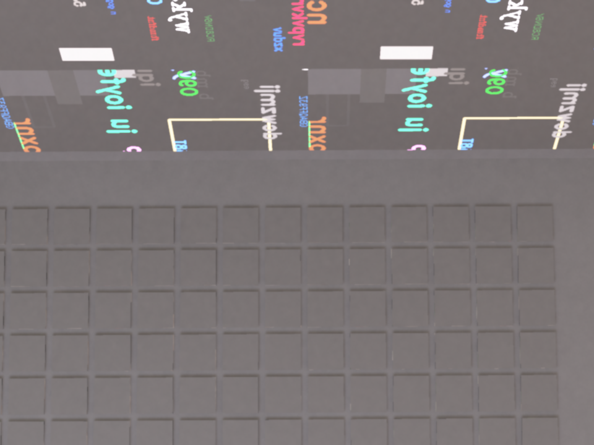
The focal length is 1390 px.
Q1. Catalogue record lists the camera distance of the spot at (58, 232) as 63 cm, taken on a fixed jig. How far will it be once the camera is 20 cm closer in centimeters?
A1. 43 cm

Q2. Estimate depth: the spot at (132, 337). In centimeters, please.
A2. 62.5 cm

